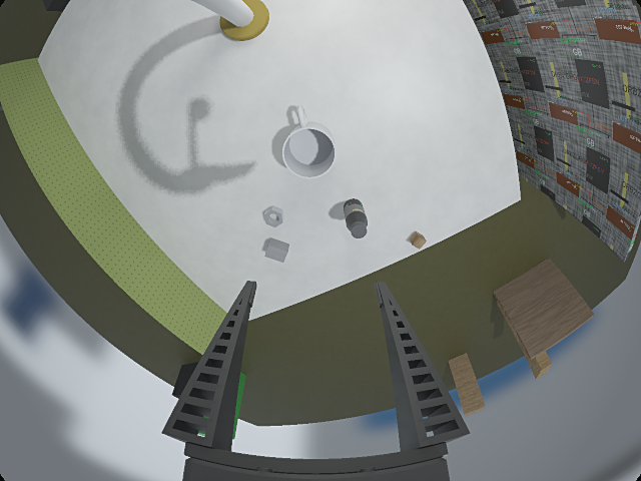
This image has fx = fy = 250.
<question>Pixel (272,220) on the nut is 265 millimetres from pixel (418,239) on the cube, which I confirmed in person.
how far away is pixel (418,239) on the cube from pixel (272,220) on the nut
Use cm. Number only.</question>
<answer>26.5</answer>
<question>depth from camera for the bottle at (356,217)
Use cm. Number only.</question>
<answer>36</answer>
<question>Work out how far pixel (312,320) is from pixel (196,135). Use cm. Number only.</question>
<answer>151.1</answer>
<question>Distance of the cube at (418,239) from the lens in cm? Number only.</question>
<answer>43</answer>
